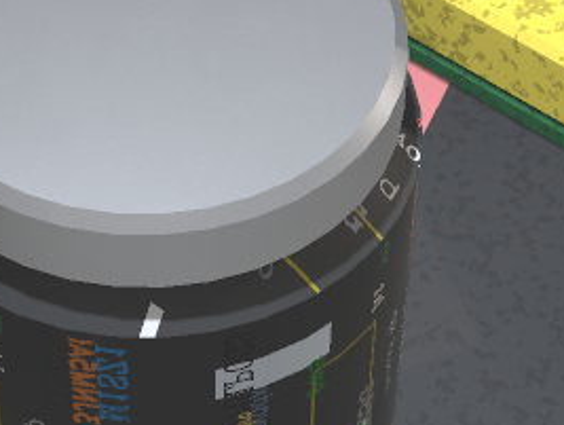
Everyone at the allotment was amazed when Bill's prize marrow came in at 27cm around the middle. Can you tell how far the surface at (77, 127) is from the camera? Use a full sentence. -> The camera depth at the surface at (77, 127) is 32.1cm.
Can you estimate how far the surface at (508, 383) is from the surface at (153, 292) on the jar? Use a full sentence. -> Taking depth into account, the surface at (153, 292) on the jar and the surface at (508, 383) are 17.4cm apart.
